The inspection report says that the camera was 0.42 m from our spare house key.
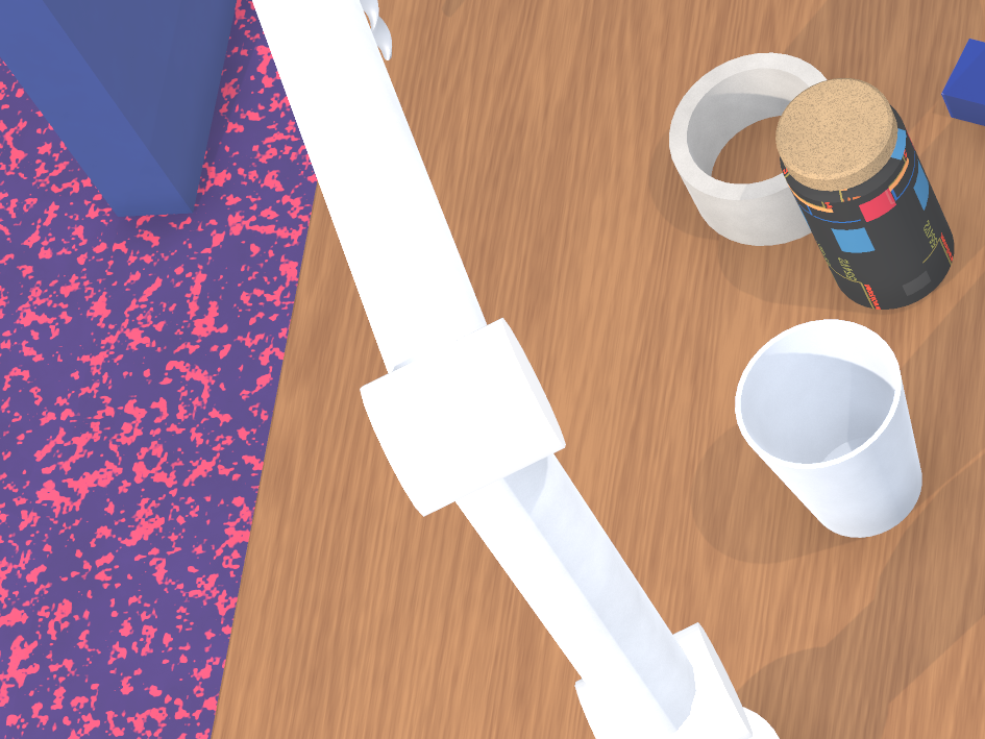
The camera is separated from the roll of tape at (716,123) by 2.49 m.
